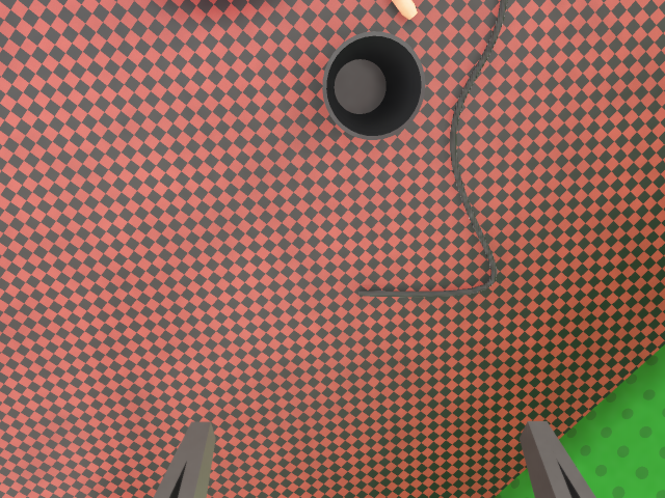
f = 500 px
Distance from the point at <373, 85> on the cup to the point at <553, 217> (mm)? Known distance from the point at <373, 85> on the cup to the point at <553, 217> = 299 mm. 299
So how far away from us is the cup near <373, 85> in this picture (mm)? 603
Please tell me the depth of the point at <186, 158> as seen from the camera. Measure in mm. 621
